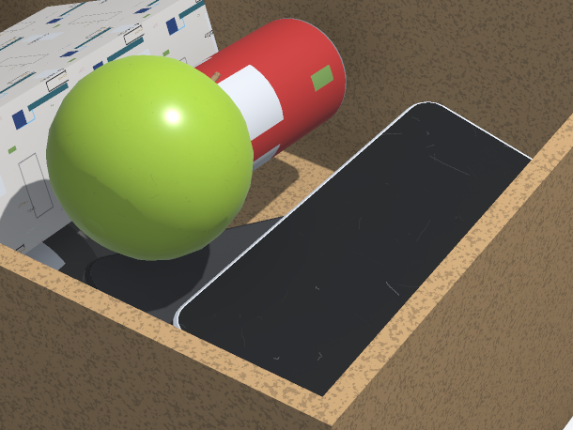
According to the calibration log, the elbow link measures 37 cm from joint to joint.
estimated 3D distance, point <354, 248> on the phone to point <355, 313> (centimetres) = 3
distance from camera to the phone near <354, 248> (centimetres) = 70
